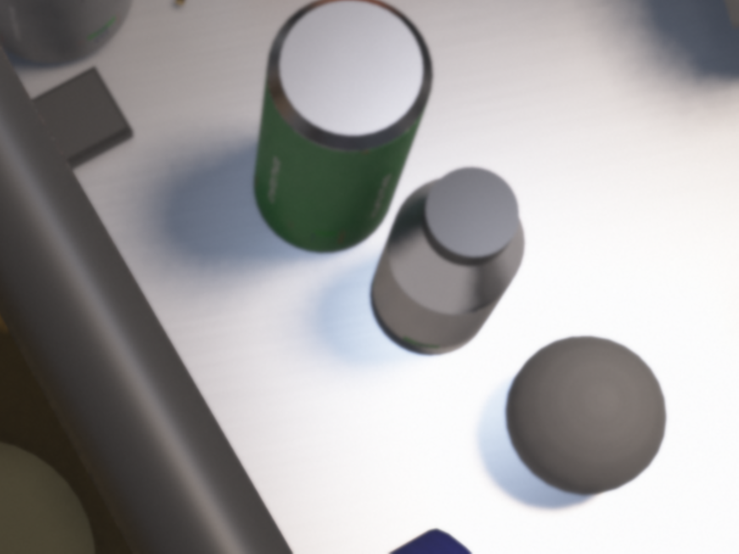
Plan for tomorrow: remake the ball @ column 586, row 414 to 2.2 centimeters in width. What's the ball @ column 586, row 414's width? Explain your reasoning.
Distance ~ 70.1 cm
Endpoints: (528, 356), (643, 472)
Apparent size = sqrt((643 - 528)**2 + (472 - 356)**2) = 163 px
Focal length ~ 2020 px
Physical size = distance * apparent size / focal length = 70.1 * 163 / 2020 = 5.7 cm
